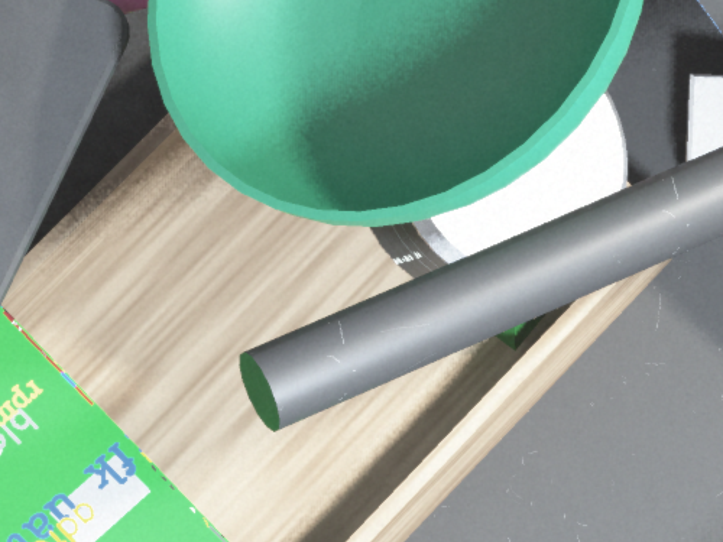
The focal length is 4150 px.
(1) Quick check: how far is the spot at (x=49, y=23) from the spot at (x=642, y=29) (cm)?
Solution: 23 cm.
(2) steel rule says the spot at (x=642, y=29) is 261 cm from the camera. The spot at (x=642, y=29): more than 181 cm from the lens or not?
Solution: Yes.
